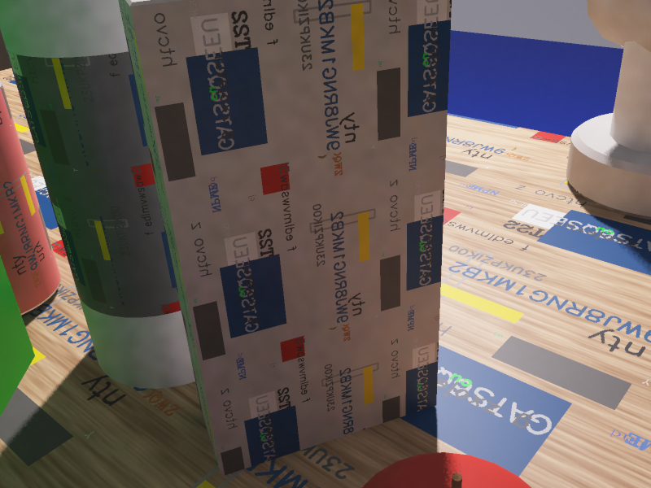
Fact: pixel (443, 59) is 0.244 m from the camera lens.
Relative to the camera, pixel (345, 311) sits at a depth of 0.282 m.
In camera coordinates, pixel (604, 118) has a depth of 0.561 m.
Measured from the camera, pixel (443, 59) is 0.244 m away.
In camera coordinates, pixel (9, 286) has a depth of 0.361 m.
